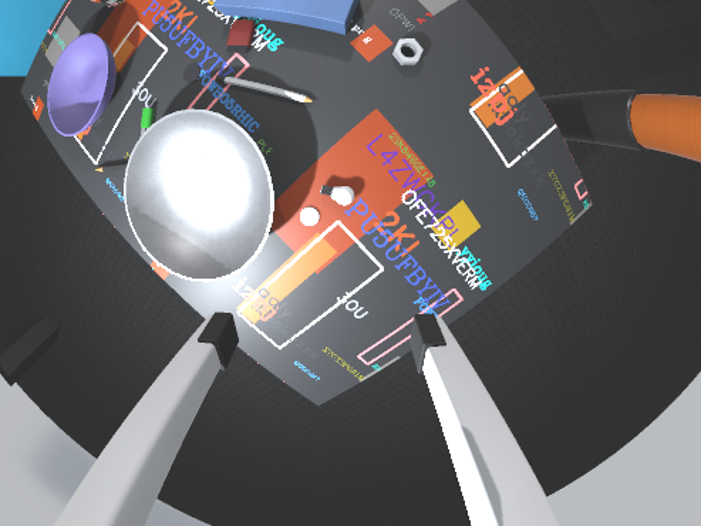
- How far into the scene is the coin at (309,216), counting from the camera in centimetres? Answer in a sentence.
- The camera depth at the coin at (309,216) is 31.6 centimetres.
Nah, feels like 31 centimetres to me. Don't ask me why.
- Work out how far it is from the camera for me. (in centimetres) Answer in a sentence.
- Relative to the camera, the coin at (309,216) sits at a depth of 31.6 centimetres.
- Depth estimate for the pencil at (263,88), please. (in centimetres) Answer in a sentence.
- In camera coordinates, the pencil at (263,88) has a depth of 25.5 centimetres.
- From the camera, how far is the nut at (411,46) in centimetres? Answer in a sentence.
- The z-distance from the camera to the nut at (411,46) is 23.7 centimetres.
